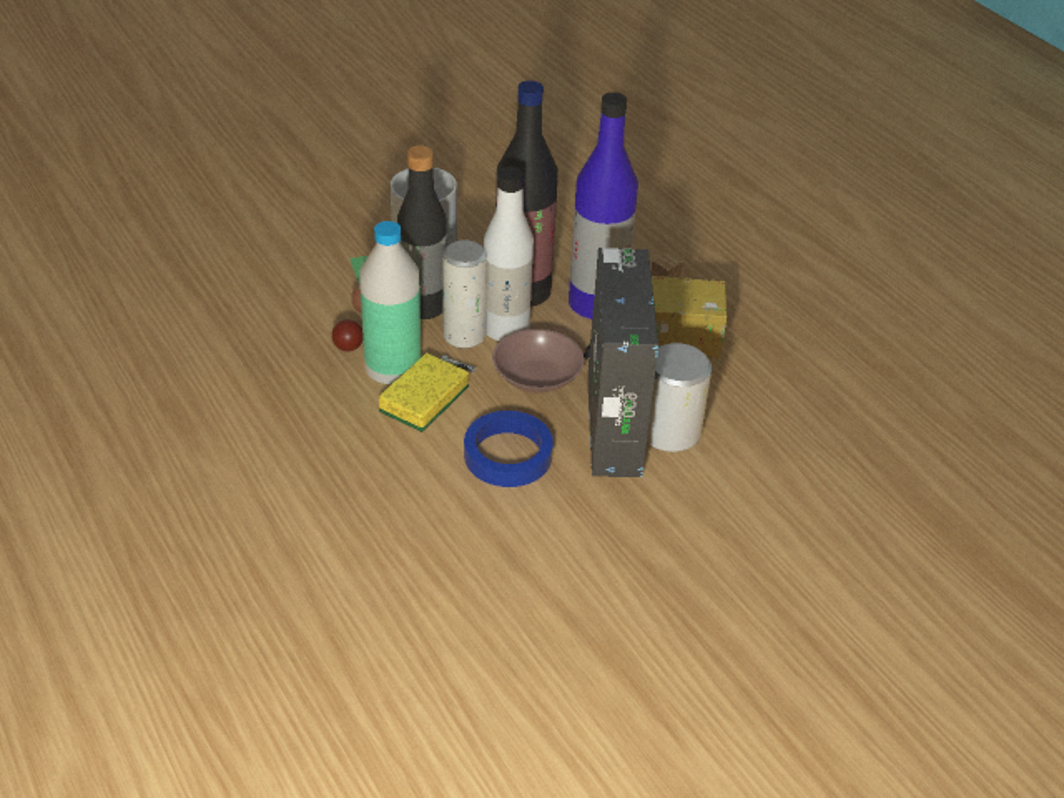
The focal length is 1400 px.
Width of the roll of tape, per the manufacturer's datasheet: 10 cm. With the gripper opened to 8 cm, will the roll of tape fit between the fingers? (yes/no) No.
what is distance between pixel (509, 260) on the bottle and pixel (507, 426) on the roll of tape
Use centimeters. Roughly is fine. 21
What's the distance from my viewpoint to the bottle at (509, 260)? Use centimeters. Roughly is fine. 172
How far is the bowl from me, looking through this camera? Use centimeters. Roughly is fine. 177
